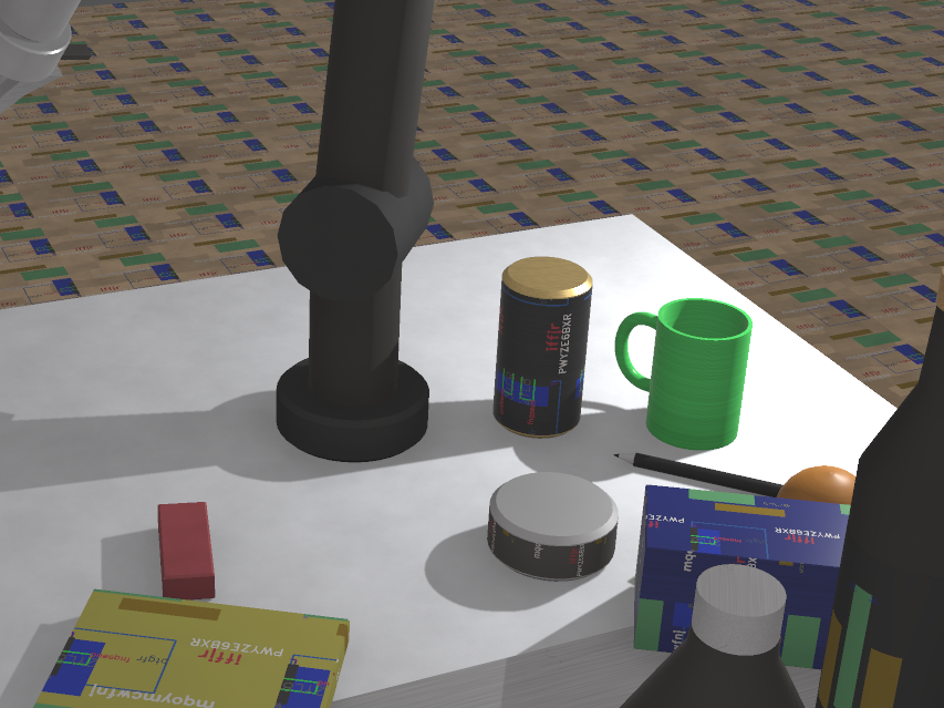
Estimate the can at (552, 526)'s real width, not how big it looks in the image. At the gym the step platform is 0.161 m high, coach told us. 0.082 m
